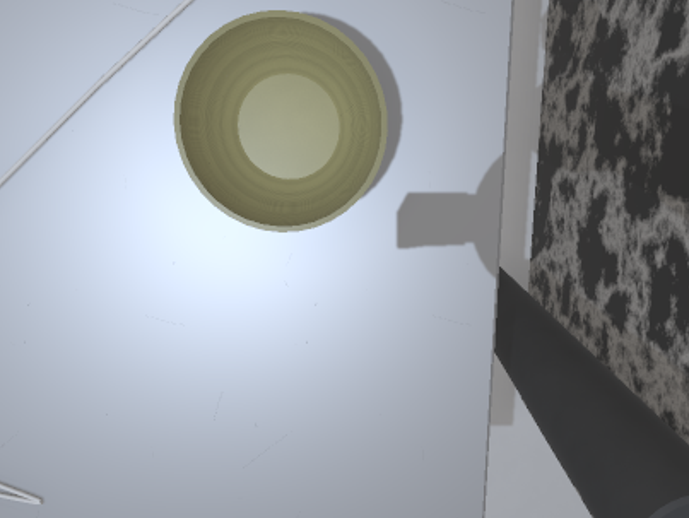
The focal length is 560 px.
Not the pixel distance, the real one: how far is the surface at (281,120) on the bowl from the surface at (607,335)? Around 20.6 in, point to point.
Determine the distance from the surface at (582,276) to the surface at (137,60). roughly 24.6 in
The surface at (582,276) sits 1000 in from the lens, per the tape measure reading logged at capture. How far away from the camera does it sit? It looks closer to 29.3 in, so I'd double-check that 1000 in.
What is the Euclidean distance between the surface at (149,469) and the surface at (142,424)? It comes to 1.2 in.
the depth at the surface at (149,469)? It's 14.3 in away.
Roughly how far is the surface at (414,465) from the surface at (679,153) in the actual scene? I'd say 15.2 in.
